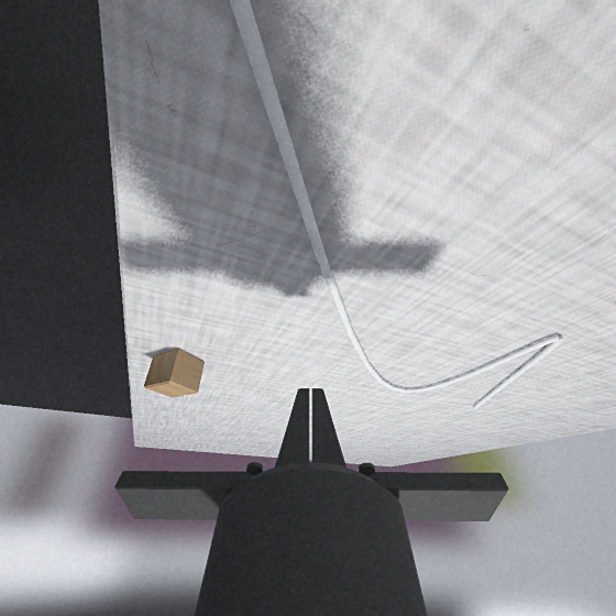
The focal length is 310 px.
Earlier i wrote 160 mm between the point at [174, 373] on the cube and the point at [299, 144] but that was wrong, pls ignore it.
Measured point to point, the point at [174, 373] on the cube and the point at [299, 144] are 179 mm apart.
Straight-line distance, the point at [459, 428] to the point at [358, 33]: 469 mm.
